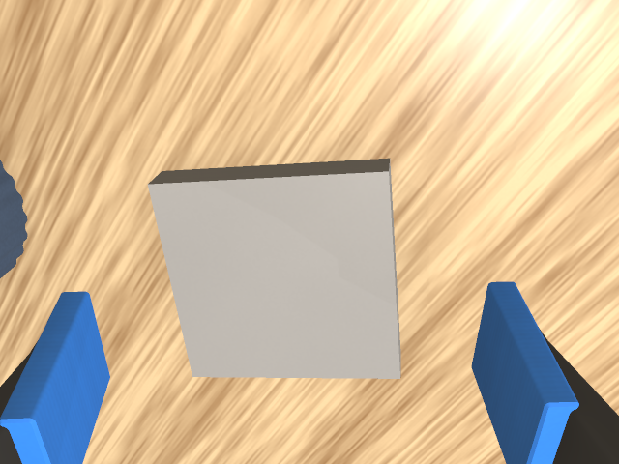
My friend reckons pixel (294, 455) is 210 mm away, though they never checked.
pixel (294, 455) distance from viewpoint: 179 mm
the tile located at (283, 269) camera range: 141 mm
